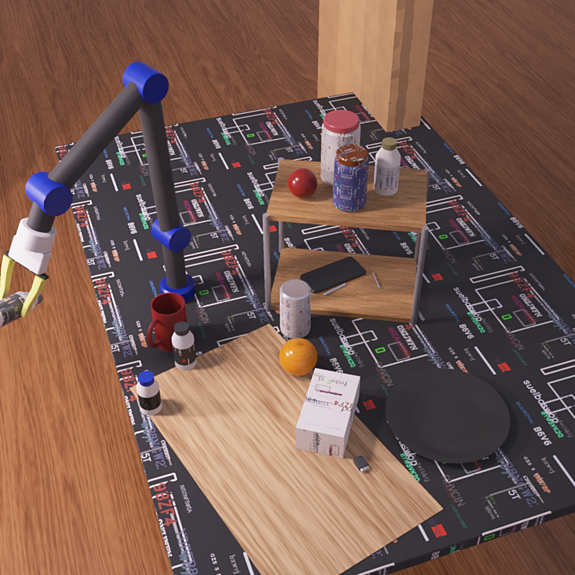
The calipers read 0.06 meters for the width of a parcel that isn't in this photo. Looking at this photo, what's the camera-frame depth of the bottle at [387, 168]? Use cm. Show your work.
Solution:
Actual span ≈ 5.0 cm
Opposite edges: (375, 165), (399, 167)
Span in the image = √((399 - 375)² + (167 - 165)²) = 24 px
Focal length ≈ 860 px
Depth = focal length · actual span / span in the image = 860 · 5.0 / 24 = 179.2 cm
